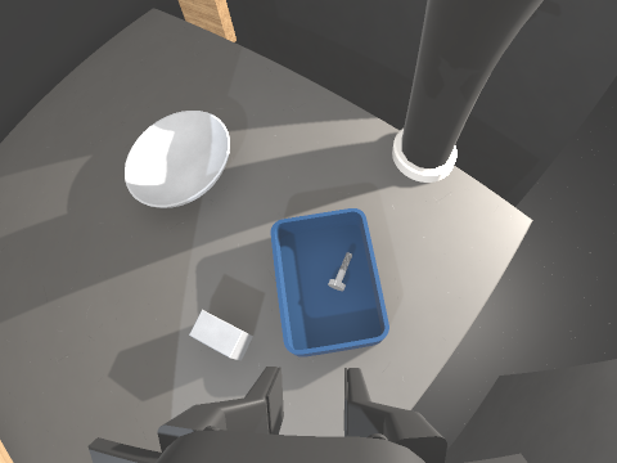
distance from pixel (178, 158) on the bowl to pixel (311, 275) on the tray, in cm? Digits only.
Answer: 27.1
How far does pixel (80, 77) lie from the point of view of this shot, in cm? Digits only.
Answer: 65.6
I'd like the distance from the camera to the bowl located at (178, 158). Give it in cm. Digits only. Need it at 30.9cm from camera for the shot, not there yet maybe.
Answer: 52.7
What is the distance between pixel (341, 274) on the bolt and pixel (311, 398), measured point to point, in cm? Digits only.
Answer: 14.6
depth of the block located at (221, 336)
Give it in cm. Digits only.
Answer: 37.6
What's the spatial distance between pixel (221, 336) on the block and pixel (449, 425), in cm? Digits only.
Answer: 100.6
